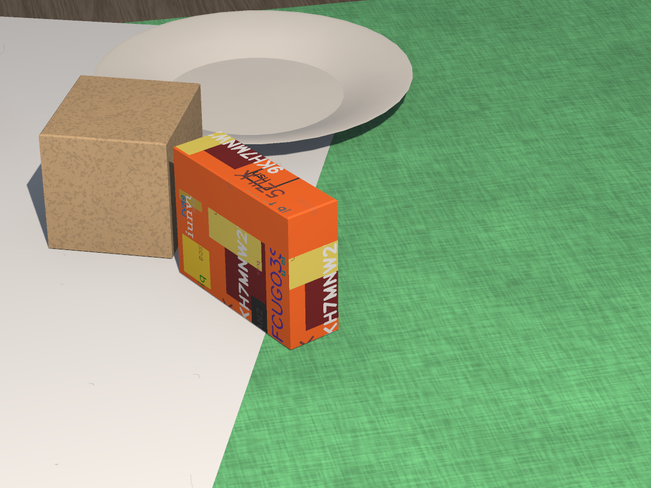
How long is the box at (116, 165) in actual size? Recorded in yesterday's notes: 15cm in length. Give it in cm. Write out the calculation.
True size ≈ 15.0 cm (as stated)
No estimate is needed, so the answer is 15.0 cm.
